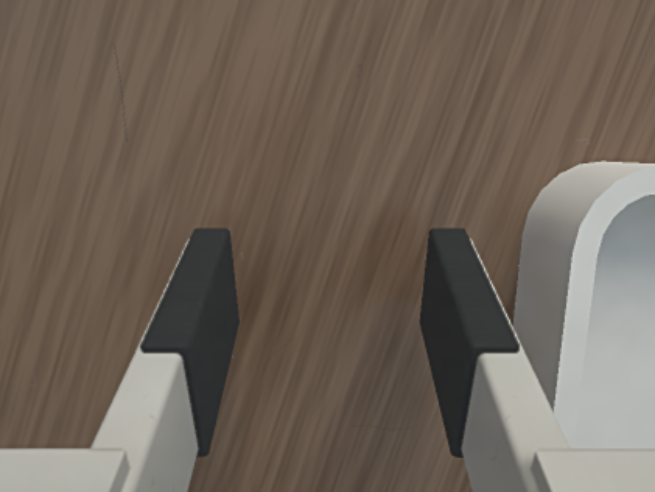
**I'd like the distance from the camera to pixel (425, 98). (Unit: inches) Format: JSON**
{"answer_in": 4}

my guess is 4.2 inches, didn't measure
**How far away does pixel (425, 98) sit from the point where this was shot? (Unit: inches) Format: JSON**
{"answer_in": 4}

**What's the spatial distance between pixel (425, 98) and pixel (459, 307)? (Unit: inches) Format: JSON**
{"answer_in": 1.8}

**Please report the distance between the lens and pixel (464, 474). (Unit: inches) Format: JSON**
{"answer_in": 4.7}

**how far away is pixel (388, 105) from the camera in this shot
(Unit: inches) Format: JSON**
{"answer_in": 3.9}

